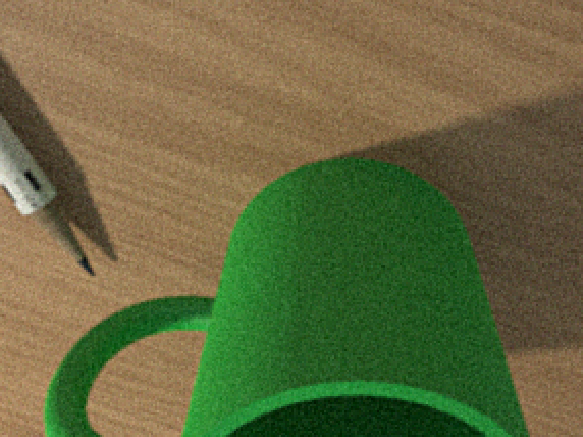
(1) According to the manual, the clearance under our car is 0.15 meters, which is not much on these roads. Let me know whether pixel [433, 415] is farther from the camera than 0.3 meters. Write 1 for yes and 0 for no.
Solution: 0
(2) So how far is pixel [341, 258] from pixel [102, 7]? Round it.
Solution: About 0.1 meters, straight-line.
